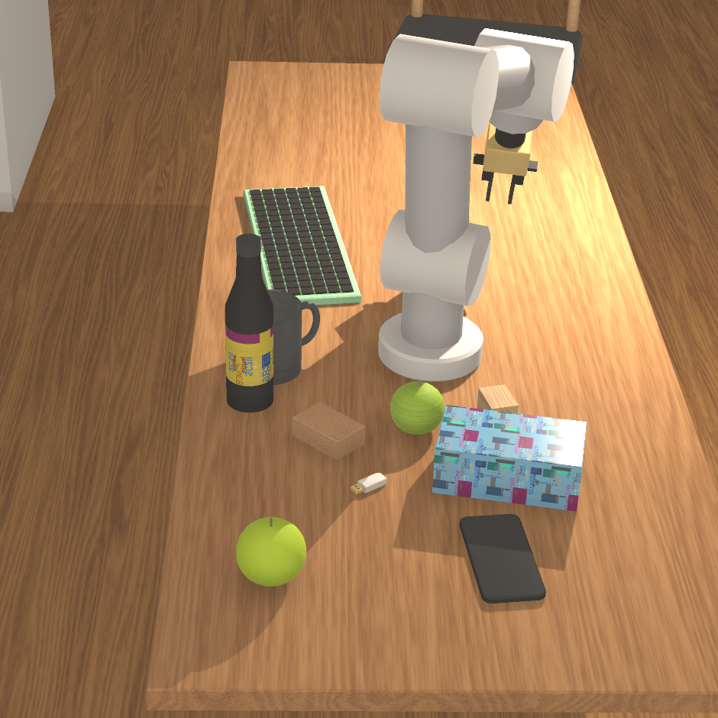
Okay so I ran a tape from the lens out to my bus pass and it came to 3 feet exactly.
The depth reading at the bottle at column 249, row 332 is 6.4 feet.
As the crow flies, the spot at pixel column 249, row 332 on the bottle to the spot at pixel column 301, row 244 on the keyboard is 1.5 feet.
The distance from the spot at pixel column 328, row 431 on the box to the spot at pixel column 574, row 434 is 1 foot.
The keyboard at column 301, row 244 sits 7.7 feet from the camera.
